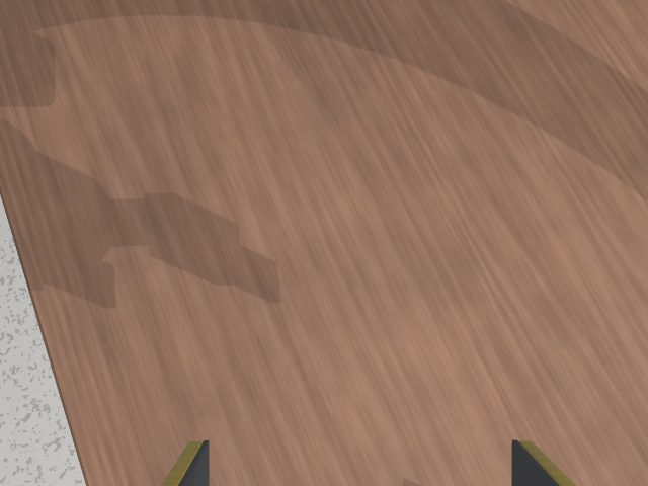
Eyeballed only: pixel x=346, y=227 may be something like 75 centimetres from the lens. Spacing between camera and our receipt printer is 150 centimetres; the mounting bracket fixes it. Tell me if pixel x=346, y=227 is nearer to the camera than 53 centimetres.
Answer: yep
